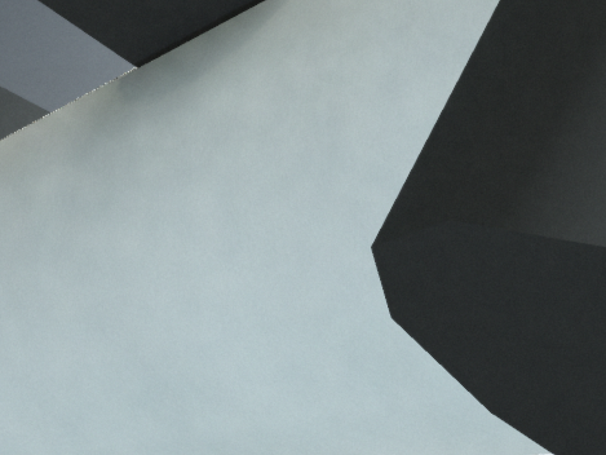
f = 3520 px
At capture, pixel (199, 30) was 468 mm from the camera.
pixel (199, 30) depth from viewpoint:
468 mm
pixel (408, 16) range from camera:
355 mm
